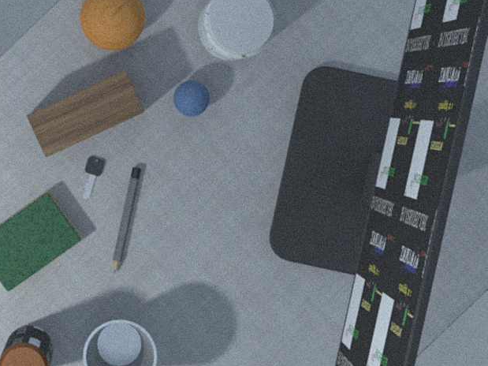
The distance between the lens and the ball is 175 cm.
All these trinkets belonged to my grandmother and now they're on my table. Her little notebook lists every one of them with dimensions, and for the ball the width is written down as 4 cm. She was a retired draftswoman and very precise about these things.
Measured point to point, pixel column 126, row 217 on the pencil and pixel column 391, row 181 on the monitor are 35 cm apart.
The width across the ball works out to 4 cm.
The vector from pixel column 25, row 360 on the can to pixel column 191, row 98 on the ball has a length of 35 cm.
